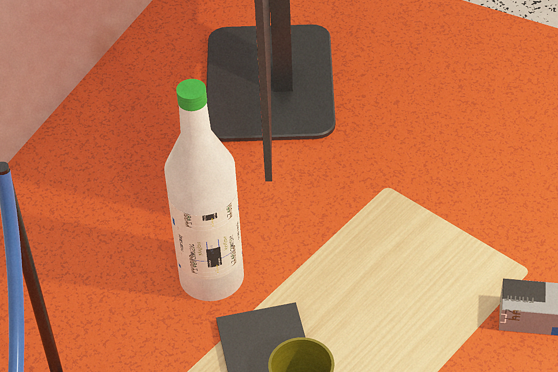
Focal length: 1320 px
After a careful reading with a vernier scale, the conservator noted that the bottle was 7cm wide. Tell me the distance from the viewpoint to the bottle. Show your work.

Real size = 7.0 cm (given)
Edge pixels: (167, 192), (236, 186)
Apparent size = sqrt((236 - 167)^2 + (192 - 186)^2) = 69 px
Distance = focal length * real size / apparent size = 1320 * 7.0 / 69 = 133.9 cm
